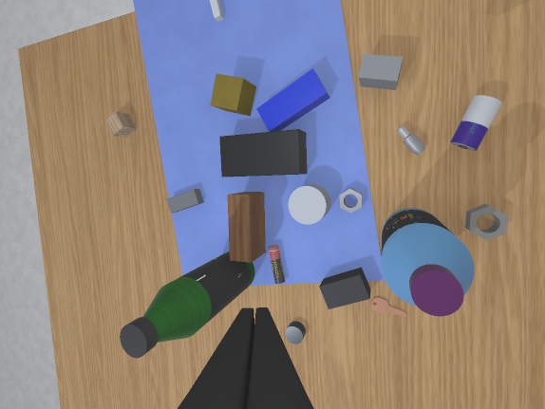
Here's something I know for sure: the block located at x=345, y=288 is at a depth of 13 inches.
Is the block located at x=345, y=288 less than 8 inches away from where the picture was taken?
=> no
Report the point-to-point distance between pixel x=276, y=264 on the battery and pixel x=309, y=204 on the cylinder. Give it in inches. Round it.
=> 4
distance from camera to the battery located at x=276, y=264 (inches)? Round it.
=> 15
